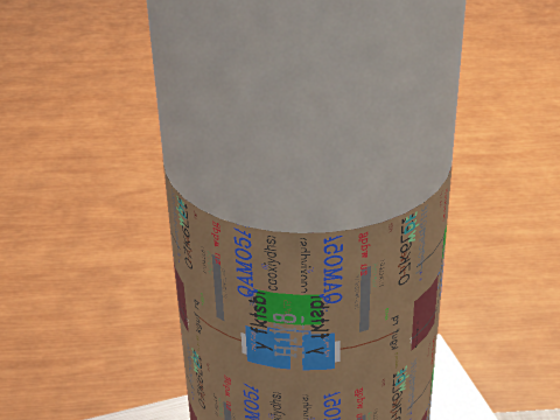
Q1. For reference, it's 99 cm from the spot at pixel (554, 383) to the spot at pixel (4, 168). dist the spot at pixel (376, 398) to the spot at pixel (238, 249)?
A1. I get 5.5 cm.

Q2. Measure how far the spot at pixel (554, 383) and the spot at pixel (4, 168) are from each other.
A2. I get 99 cm.

